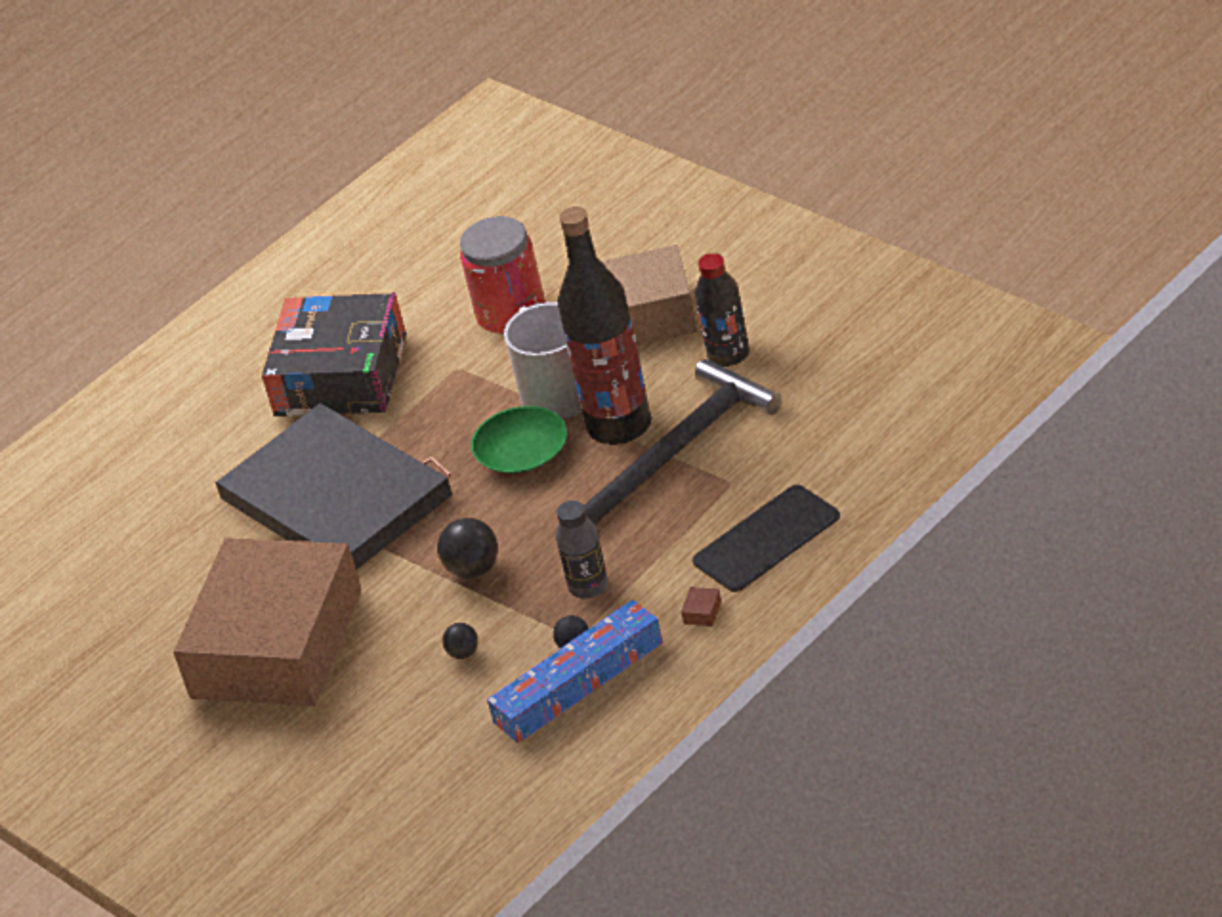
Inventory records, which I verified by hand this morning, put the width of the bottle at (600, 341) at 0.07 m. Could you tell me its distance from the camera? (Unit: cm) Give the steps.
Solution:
Physical size ~ 7.0 cm, as given
Edges: (563, 332), (629, 318)
Size in the image = sqrt((629 - 563)**2 + (332 - 318)**2) = 67 px
Focal length ~ 3470 px
Depth = focal length * physical size / size in the image = 3470 * 7.0 / 67 = 362.5 cm
